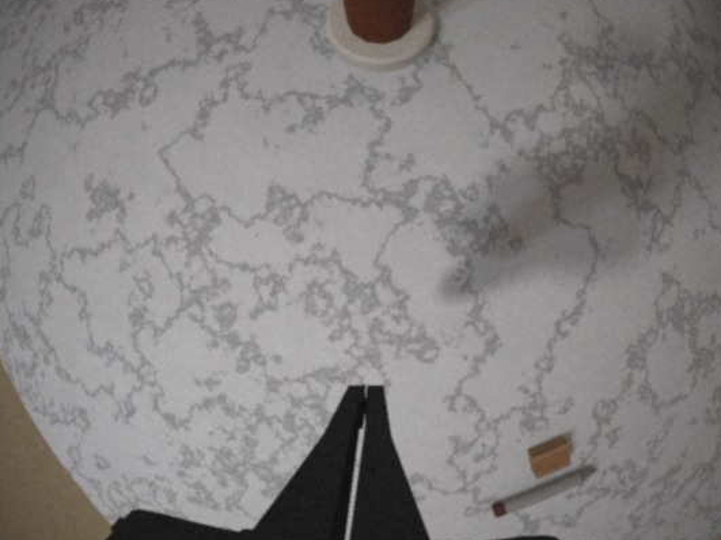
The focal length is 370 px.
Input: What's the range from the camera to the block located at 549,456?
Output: Around 28cm.
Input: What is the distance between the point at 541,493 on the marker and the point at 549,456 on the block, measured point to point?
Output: approx 5cm
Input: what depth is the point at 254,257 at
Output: Roughly 30cm from the viewpoint.
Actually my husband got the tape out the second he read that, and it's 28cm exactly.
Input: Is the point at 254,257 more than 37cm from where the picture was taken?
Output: No
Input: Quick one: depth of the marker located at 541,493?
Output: That's 27cm.
